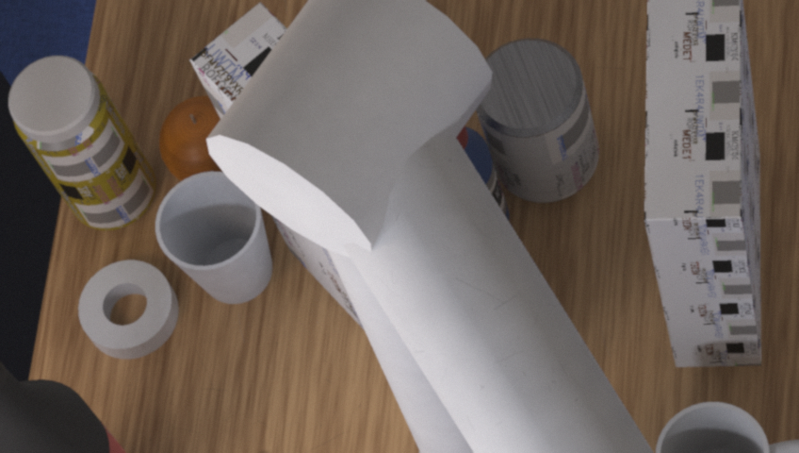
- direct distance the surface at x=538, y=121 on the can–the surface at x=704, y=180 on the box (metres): 0.2
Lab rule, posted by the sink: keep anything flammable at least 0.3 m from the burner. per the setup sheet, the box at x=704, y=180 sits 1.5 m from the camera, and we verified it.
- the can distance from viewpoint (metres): 1.7
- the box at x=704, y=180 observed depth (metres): 1.5
